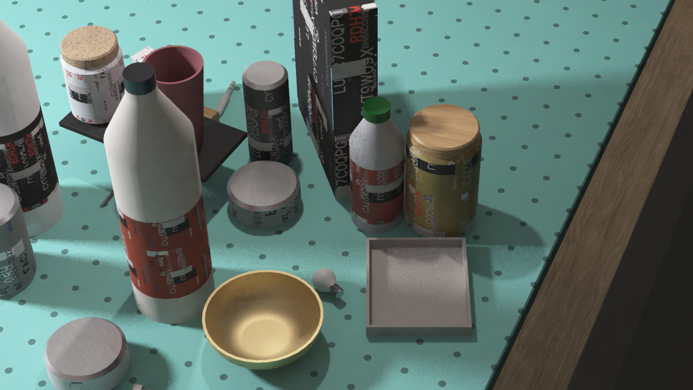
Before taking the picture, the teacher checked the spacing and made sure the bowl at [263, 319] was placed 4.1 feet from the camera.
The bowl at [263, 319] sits 4.1 feet from the camera.
